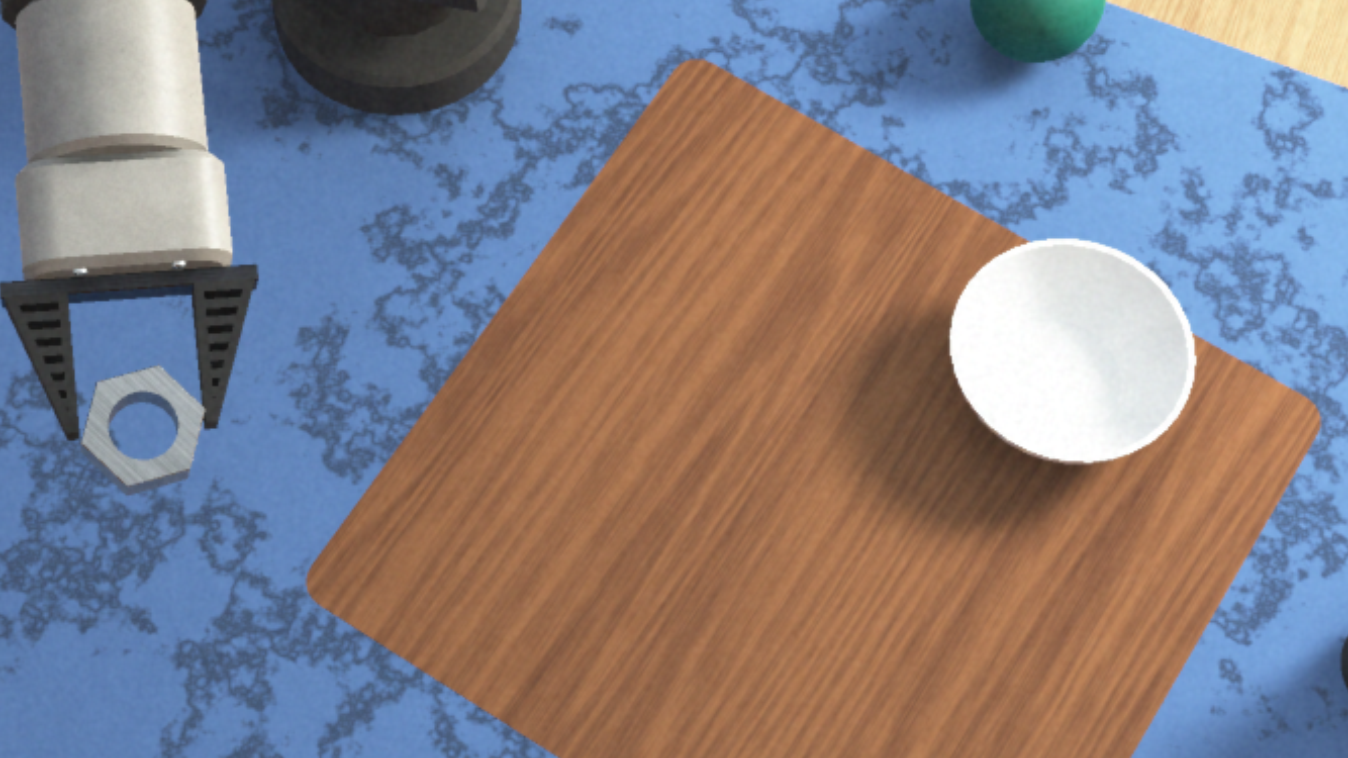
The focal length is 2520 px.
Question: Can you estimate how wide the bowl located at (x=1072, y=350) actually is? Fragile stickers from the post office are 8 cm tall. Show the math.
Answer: Depth ≈ 118.7 cm
Edge pixels: (952, 351), (1193, 351)
Size in pixels = 1193 - 952 = 241 px
Actual size = depth * size in pixels / focal length = 118.7 * 241 / 2520 = 11.4 cm
